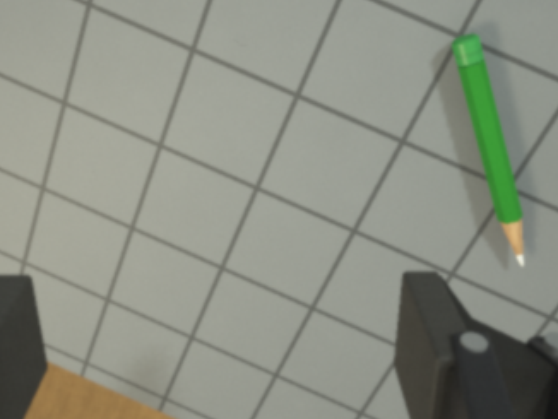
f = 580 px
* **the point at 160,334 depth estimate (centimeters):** 30.3
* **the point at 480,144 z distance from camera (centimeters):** 22.3
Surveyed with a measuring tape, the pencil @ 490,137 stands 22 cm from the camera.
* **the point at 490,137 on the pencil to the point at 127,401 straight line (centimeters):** 162.5
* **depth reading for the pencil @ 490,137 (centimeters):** 22
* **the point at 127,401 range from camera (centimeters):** 166.4
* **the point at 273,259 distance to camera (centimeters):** 27.3
